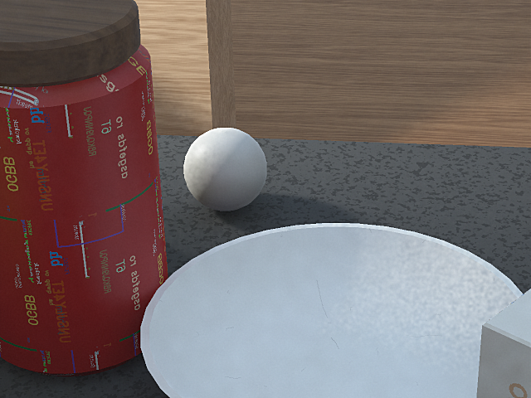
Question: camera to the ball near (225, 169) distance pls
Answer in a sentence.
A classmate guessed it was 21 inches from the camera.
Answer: The depth of the ball near (225, 169) is 19.6 inches.

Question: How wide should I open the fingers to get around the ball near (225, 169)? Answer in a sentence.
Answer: The true width of the ball near (225, 169) is 1.4 inches.

